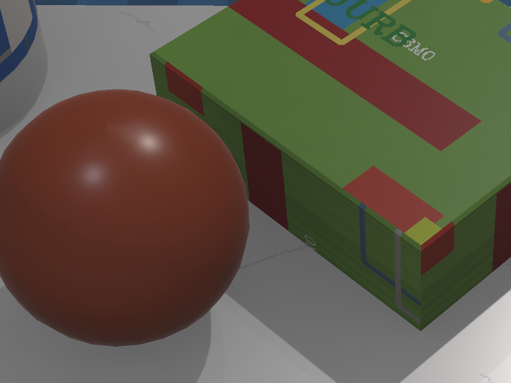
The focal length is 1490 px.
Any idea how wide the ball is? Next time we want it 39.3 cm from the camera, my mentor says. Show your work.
Depth ≈ 32.0 cm
Opposite edges: (25, 125), (209, 310)
Size in the image = √((209 − 25)² + (310 − 125)²) = 261 px
True size = depth × size in the image / focal length = 32.0 × 261 / 1490 = 5.6 cm
